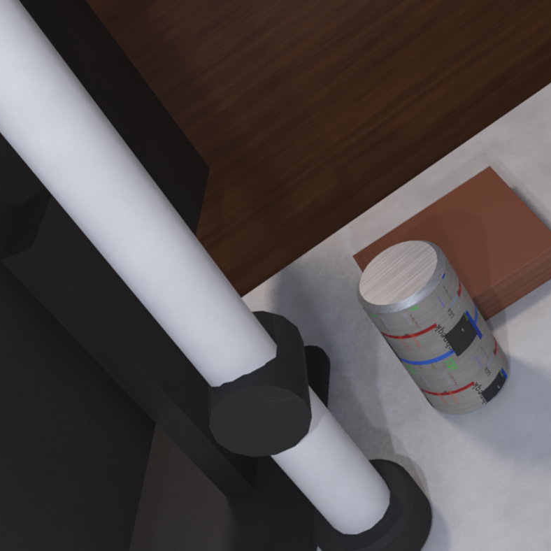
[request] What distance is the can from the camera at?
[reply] 74 centimetres
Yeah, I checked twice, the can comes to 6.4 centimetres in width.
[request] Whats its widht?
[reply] 6.4 centimetres
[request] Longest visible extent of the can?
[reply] 13.3 centimetres
